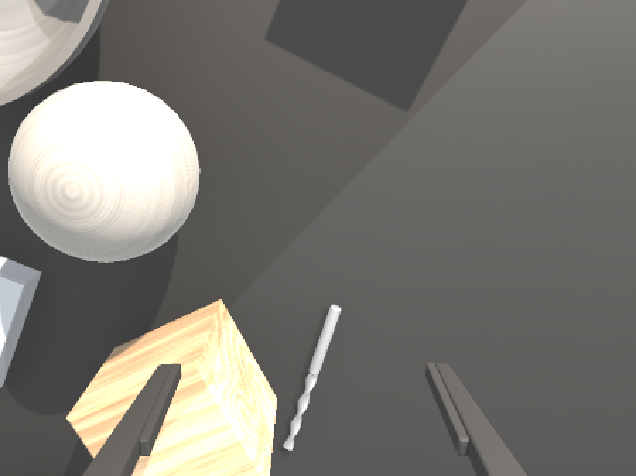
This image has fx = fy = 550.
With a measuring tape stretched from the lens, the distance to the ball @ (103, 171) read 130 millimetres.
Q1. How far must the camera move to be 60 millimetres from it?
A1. 70 millimetres

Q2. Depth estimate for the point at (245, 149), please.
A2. 178 millimetres

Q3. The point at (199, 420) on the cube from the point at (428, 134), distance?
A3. 111 millimetres

